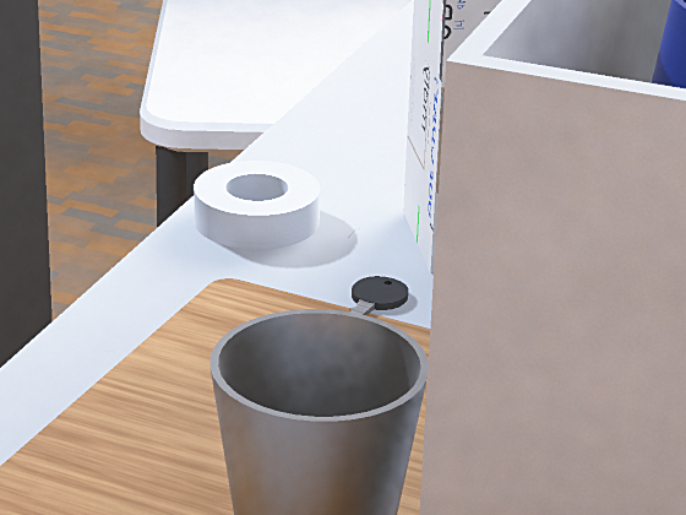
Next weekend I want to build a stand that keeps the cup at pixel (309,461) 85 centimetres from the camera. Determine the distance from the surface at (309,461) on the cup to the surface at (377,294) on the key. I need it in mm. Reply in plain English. From the surface at (309,461) on the cup to the surface at (377,294) on the key it is 251 mm.
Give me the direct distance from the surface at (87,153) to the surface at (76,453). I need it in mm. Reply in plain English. Measured point to point, the surface at (87,153) and the surface at (76,453) are 2025 mm apart.
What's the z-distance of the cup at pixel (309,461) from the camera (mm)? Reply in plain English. The distance from the camera to the cup at pixel (309,461) is 686 mm.
